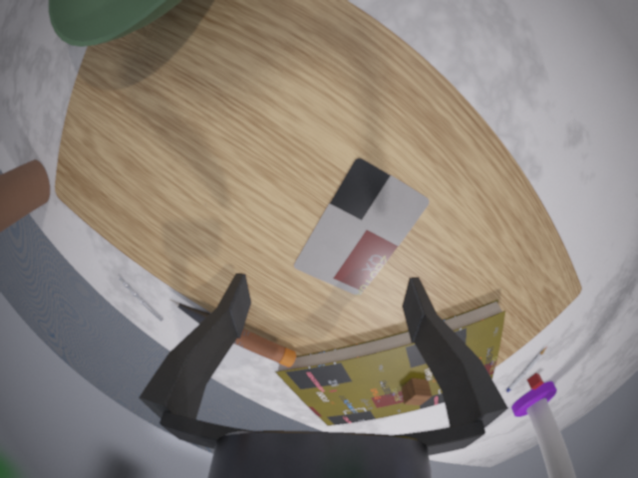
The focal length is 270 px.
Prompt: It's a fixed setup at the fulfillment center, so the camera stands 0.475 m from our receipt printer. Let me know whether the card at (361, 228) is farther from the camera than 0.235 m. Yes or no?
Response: no

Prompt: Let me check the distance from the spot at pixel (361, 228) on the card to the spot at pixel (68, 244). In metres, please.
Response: around 0.285 m

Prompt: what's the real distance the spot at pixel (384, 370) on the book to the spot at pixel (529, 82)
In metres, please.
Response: around 0.253 m

